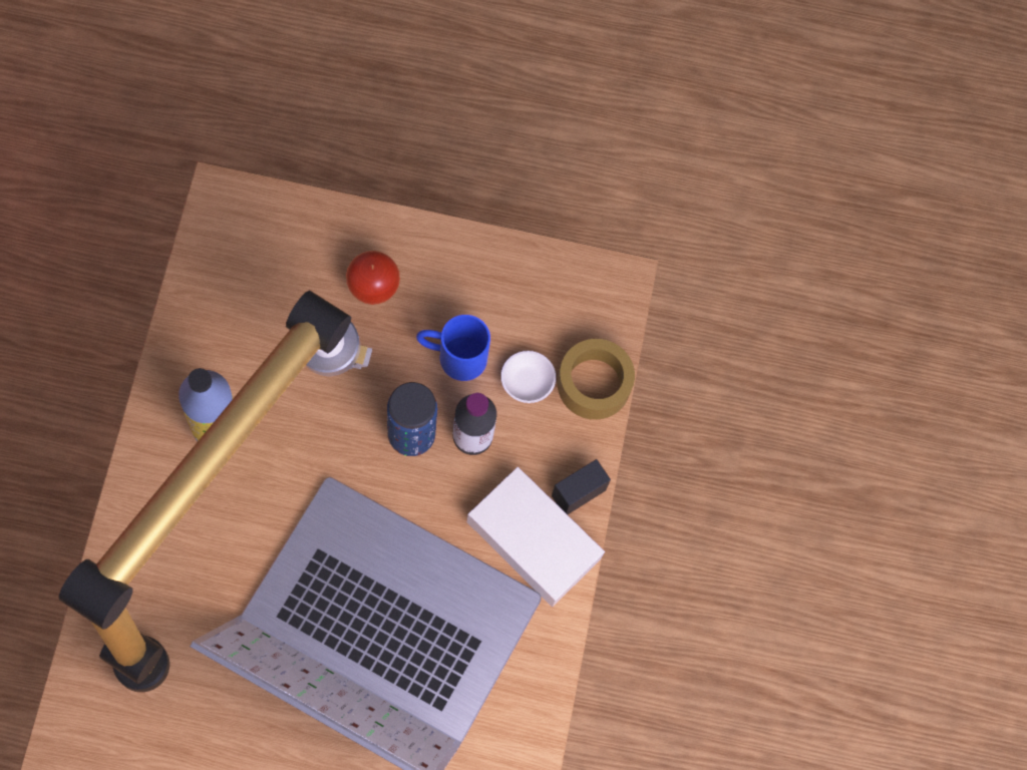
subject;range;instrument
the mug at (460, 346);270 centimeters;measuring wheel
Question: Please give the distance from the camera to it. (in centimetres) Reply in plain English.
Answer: It's 270 cm, as stated.

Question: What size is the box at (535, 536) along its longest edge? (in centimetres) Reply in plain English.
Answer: It's 18 cm long.

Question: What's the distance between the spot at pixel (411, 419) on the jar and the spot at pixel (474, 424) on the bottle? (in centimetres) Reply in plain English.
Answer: It comes to 10 cm.

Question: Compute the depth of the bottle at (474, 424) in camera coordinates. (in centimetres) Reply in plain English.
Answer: The camera is 252 cm from the bottle at (474, 424).

